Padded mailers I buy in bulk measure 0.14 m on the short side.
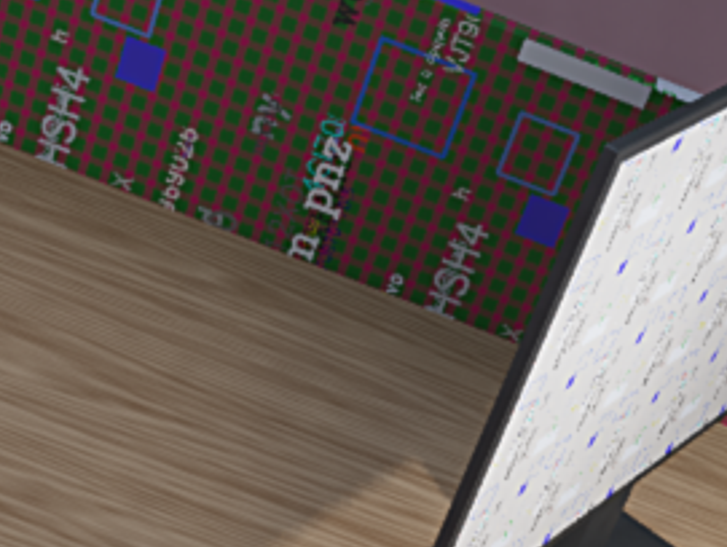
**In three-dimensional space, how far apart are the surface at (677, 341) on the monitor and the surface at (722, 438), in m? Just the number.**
0.42

